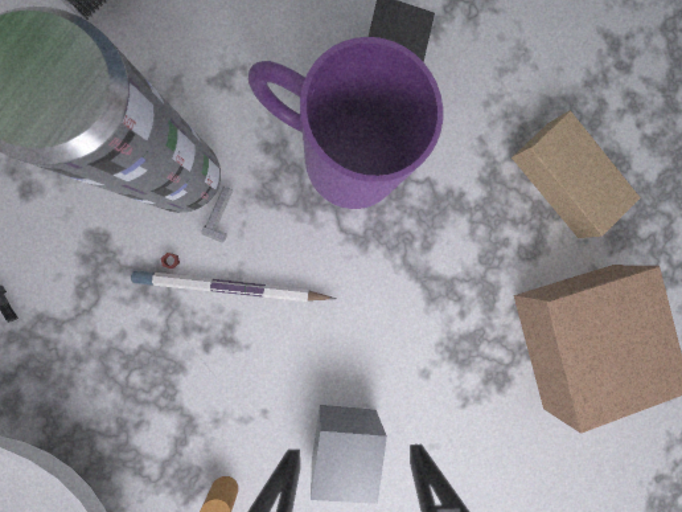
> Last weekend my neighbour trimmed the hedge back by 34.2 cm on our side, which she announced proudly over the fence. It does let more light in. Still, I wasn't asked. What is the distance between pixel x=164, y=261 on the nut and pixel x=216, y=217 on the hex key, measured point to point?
about 4.5 cm
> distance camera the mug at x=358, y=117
about 26.6 cm
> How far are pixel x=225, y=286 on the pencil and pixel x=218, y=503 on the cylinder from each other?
about 13.5 cm
